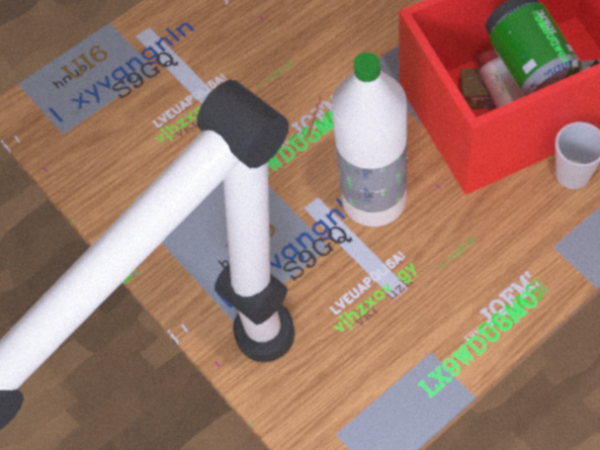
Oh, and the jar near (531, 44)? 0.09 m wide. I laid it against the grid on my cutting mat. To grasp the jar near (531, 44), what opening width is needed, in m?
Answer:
0.09 m.
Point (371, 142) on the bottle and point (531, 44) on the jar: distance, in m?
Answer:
0.29 m.
